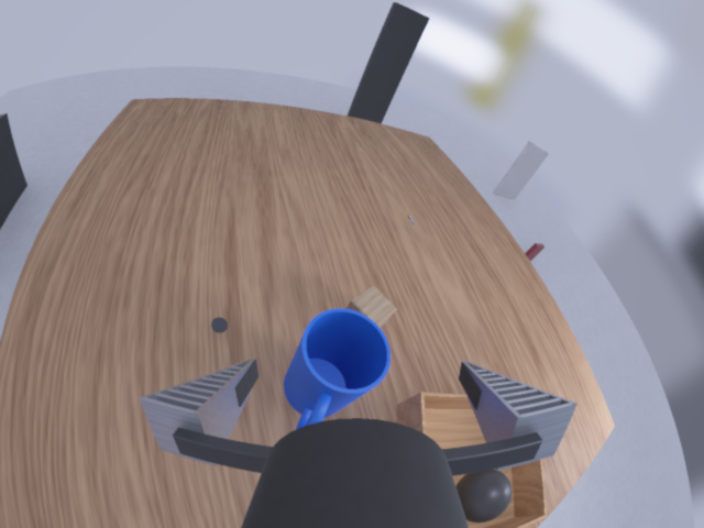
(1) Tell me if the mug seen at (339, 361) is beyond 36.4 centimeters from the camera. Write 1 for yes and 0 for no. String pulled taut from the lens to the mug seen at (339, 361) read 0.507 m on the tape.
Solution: 1
